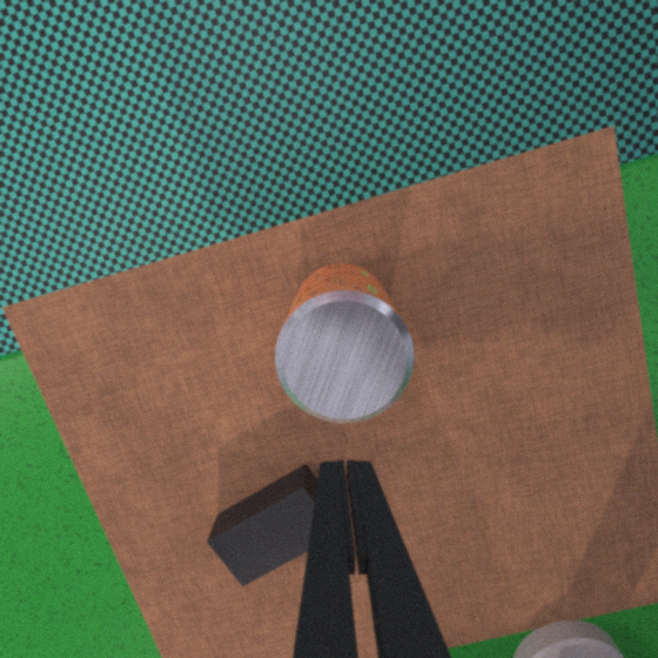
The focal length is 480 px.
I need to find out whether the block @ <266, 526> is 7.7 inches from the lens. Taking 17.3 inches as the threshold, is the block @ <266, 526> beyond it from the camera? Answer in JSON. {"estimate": false}
